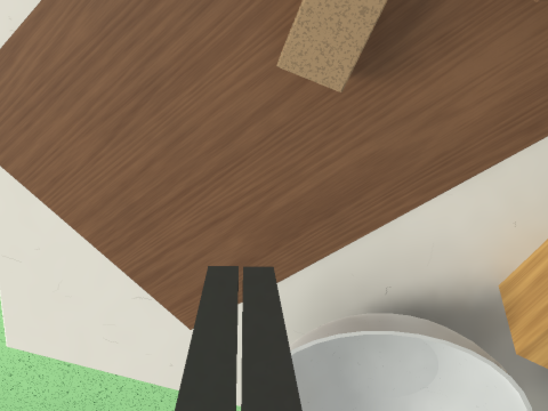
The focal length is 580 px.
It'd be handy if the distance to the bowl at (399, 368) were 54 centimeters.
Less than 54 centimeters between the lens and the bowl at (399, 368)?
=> Yes
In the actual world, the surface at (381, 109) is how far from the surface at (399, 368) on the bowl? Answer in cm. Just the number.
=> 21
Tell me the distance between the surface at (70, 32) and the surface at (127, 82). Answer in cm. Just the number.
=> 4
